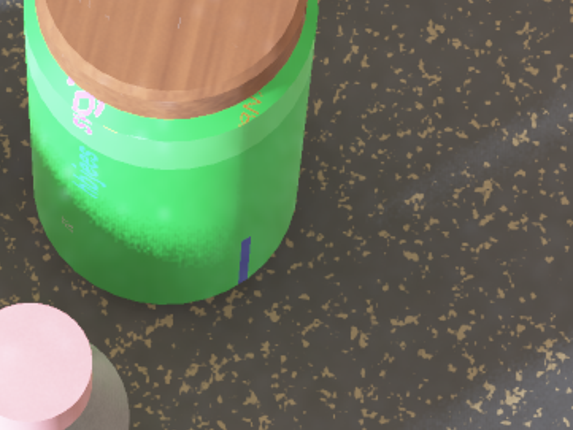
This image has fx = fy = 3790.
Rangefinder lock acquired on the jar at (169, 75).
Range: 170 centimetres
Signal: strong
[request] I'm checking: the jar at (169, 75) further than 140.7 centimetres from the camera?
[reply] Yes
